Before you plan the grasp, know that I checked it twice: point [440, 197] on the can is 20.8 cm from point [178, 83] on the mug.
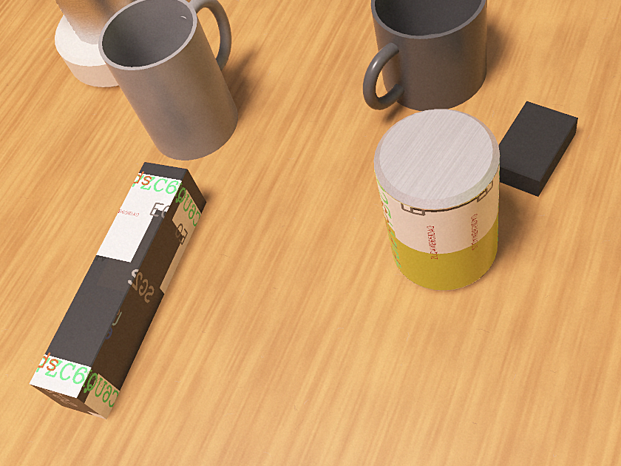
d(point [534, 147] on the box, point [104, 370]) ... 30.2 cm
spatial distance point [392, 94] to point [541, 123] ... 10.3 cm
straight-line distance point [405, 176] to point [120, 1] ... 31.3 cm
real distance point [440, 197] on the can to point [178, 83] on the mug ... 20.8 cm
